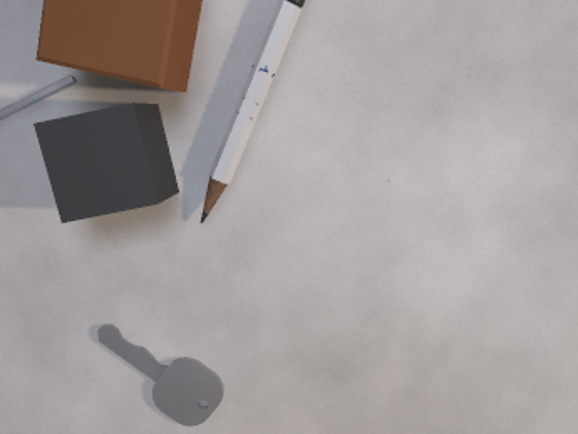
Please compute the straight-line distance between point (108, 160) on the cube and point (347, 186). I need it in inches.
3.4 in.

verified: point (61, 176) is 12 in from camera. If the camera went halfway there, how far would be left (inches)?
6 in.

